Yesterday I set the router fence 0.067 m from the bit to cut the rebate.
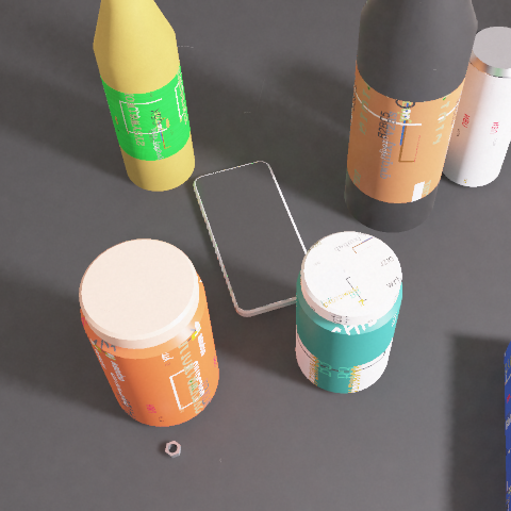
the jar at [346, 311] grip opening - 0.065 m
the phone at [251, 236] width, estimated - 0.069 m
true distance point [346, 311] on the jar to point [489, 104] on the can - 0.217 m
